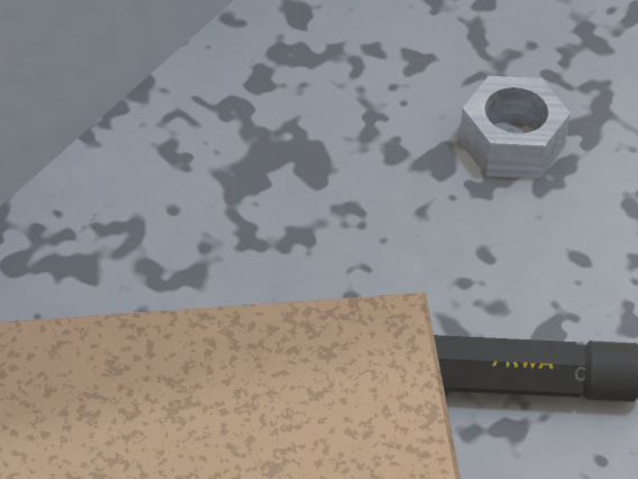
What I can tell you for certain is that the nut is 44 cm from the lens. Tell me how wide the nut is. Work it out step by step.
Depth ≈ 44.0 cm, as given
Endpoints: (460, 124), (567, 130)
Size in pixels = √((567 − 460)² + (130 − 124)²) = 107 px
Focal length ≈ 2500 px
Real size = depth × size in pixels ÷ focal length = 44.0 × 107 ÷ 2500 = 1.9 cm
